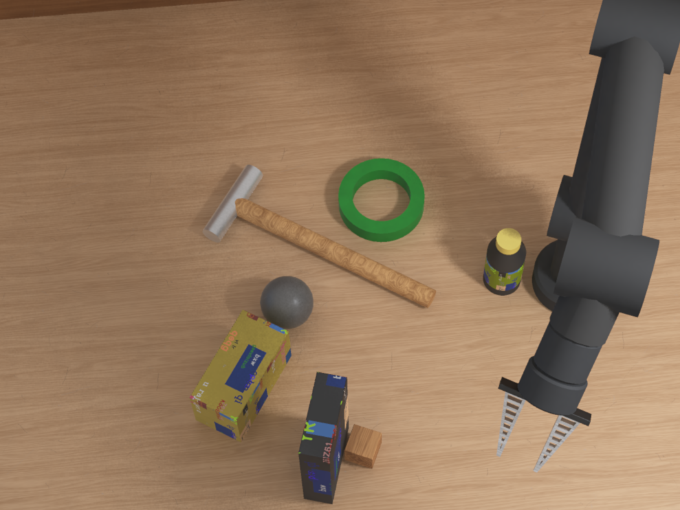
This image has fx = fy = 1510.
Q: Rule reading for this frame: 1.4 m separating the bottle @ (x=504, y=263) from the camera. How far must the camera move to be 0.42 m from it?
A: Going by the figure you gave, it's 0.98 m.
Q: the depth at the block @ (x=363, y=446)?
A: 1.36 m.
